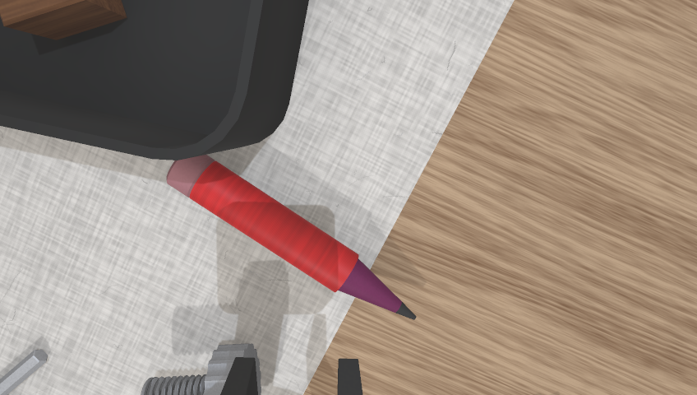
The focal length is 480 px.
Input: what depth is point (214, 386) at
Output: 178 millimeters
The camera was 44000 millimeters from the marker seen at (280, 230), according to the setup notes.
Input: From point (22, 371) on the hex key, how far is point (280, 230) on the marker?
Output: 135 millimeters
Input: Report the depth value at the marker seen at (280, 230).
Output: Roughly 183 millimeters. The 44000 millimeters figure must have the wrong number or unit.
